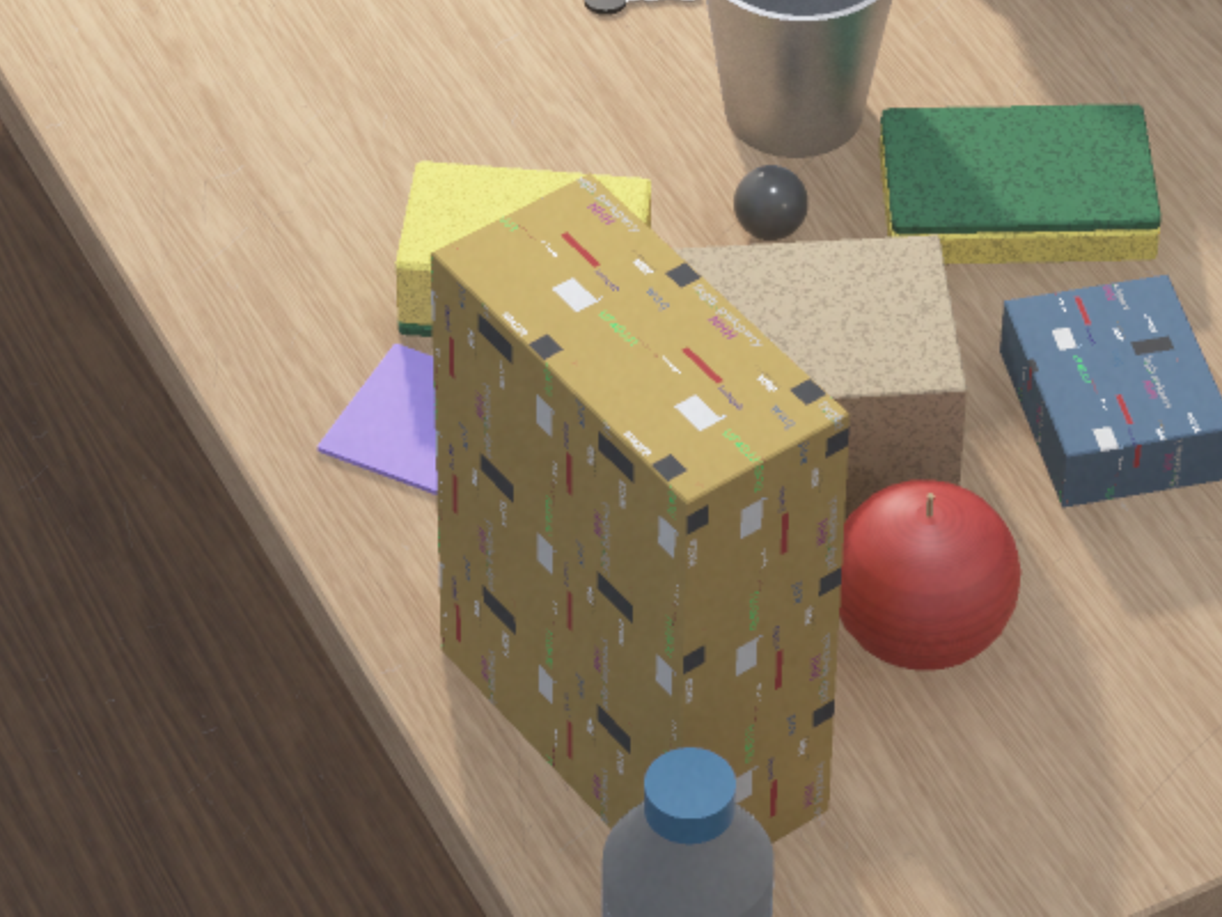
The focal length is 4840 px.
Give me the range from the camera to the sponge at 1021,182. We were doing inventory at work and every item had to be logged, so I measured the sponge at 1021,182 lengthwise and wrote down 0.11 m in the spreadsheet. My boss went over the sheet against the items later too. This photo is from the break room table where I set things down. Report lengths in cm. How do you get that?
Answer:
Actual size = 11.0 cm, as given
Opposite edges: (884, 186), (1154, 181)
Size in pixels = sqrt((1154 - 884)^2 + (186 - 181)^2) = 270 px
Depth = focal length * actual size / size in pixels = 4840 * 11.0 / 270 = 197.2 cm
